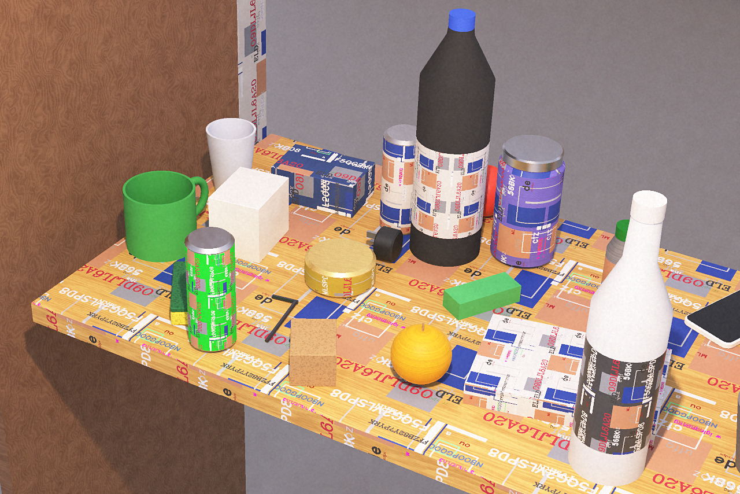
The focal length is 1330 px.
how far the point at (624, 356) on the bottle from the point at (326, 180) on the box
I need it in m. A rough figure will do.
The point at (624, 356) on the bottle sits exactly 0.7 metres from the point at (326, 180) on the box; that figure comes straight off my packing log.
Using the given value, 0.7 metres.

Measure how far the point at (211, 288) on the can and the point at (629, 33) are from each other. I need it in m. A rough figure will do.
I get 3.7 metres.

